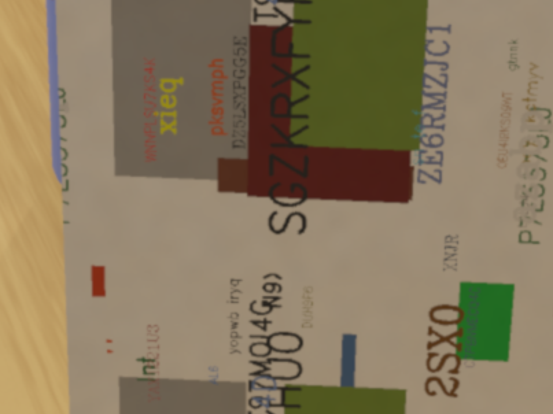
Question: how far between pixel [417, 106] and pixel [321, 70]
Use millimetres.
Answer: 15 millimetres

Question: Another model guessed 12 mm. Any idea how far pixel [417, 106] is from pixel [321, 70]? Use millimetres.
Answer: 15 millimetres

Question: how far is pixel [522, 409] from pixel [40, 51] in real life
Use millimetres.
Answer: 249 millimetres

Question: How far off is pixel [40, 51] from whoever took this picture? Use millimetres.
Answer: 562 millimetres

